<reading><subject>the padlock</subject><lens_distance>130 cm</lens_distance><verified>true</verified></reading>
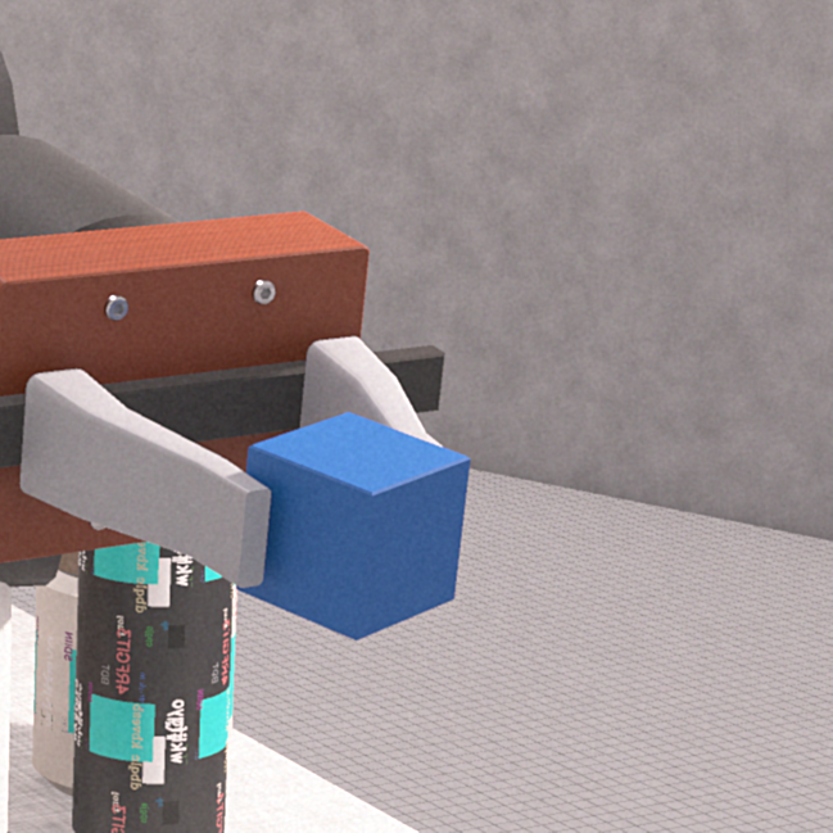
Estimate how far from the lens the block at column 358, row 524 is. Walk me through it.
Actual size: about 3.7 cm
Opposite edges: (268, 516), (461, 538)
Apparent size = sqrt((461 - 268)^2 + (538 - 516)^2) = 194 px
Focal length: about 3390 px
Distance from the camera = focal length * actual size / apparent size = 3390 * 3.7 / 194 = 64.7 cm
